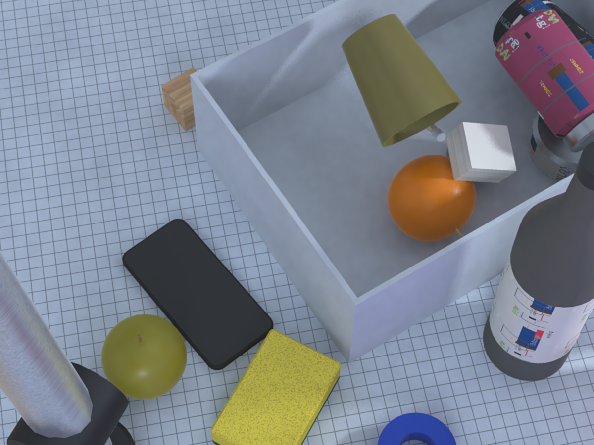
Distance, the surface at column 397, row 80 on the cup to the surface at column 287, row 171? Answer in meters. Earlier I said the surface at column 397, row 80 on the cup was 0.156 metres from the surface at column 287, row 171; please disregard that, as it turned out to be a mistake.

About 0.177 metres

